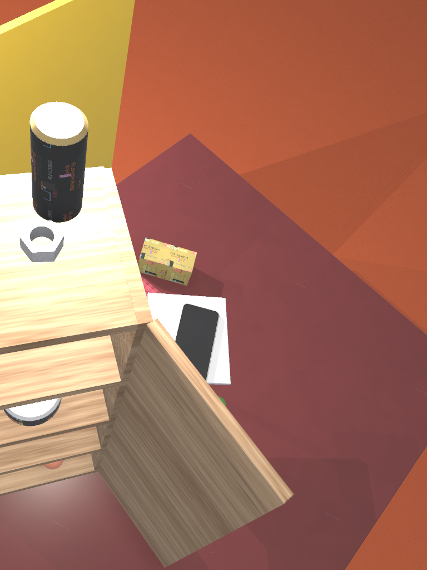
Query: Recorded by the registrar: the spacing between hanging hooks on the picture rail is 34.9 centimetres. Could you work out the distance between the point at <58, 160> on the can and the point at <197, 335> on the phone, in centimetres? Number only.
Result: 65.6
